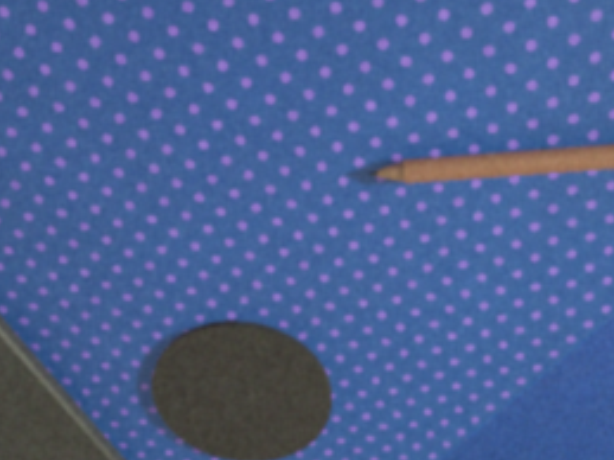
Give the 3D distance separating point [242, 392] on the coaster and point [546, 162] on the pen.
About 173 mm.

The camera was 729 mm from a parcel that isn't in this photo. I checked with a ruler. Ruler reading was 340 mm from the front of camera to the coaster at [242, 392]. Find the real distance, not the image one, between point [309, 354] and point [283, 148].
About 99 mm.

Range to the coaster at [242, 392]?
340 mm.

